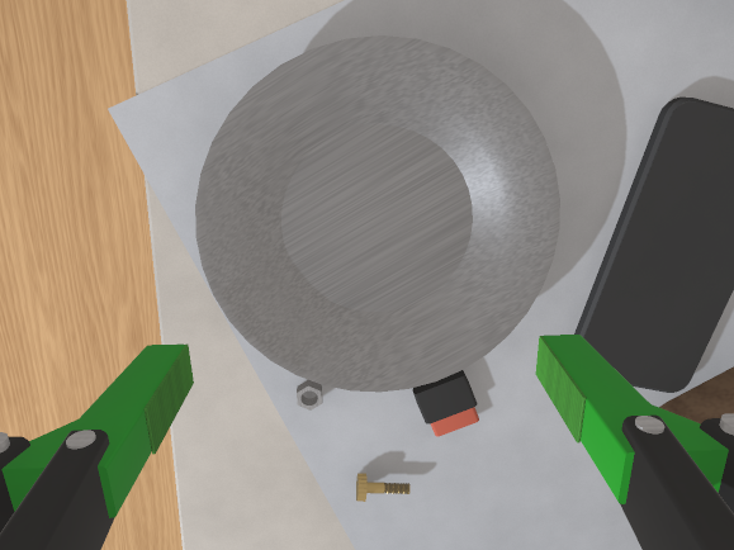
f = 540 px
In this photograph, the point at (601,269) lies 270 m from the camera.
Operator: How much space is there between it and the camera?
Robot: It looks closer to 269mm, so I'd double-check that 270 m.
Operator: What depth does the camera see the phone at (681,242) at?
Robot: Roughly 261mm
